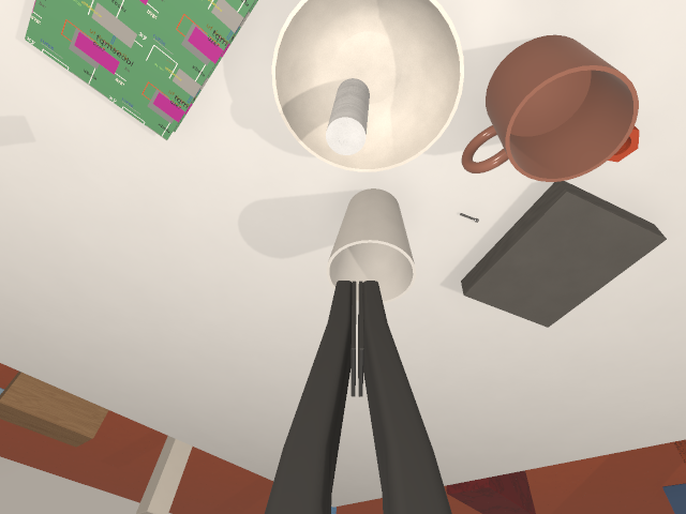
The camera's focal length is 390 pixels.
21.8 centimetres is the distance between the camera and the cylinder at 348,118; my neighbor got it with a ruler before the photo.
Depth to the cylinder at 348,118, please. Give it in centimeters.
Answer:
21.8 centimetres.
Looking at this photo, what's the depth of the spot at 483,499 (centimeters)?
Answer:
141.9 centimetres.
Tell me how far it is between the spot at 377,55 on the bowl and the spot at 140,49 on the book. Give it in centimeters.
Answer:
15.5 centimetres.
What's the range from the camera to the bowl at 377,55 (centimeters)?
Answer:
25.7 centimetres.
